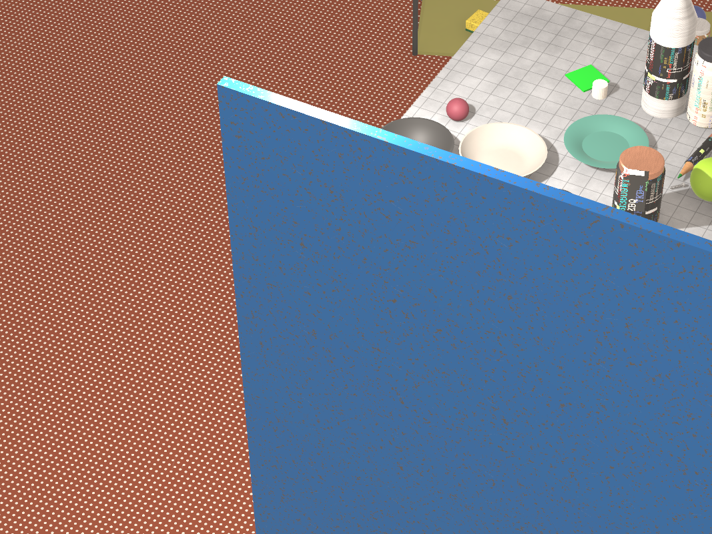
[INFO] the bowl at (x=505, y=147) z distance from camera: 297 cm
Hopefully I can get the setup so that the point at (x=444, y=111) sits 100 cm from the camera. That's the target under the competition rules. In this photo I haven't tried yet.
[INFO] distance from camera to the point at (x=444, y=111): 305 cm
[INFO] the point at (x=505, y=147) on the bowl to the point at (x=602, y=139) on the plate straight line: 17 cm
